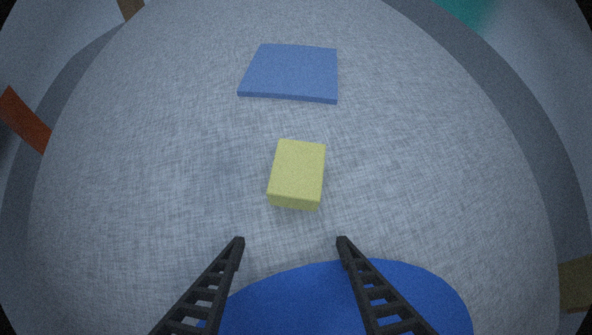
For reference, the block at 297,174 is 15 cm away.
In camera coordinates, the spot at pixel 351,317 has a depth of 12 cm.
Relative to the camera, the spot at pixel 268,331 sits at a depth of 11.3 cm.
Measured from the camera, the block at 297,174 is 15 cm away.
